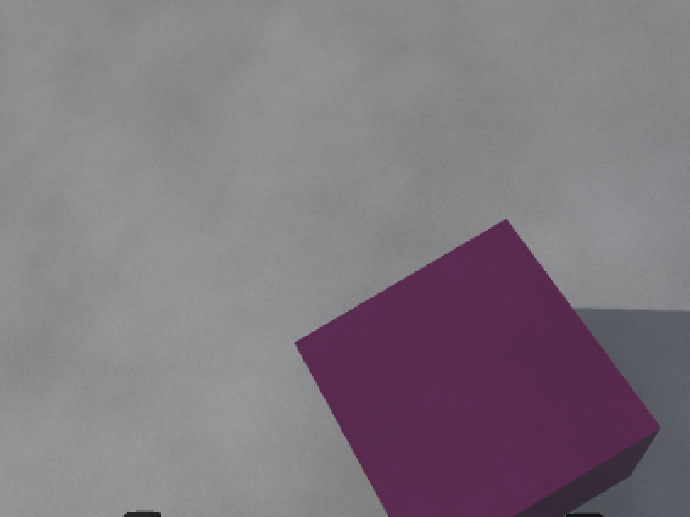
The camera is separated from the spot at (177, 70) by 0.246 m.
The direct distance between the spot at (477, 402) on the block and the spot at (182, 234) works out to 0.108 m.
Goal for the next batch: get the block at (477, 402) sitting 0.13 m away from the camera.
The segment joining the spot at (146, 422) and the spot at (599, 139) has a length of 0.132 m.
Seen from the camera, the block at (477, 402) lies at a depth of 0.143 m.
